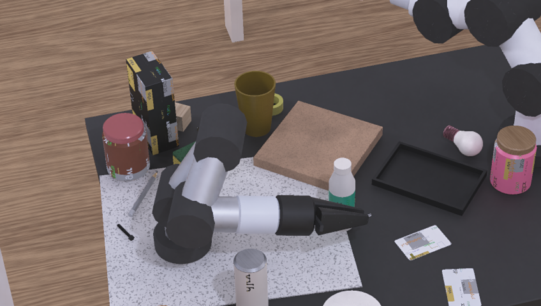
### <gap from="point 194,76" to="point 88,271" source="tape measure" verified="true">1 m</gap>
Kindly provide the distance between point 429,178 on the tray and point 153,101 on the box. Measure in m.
0.6

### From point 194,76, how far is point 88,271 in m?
1

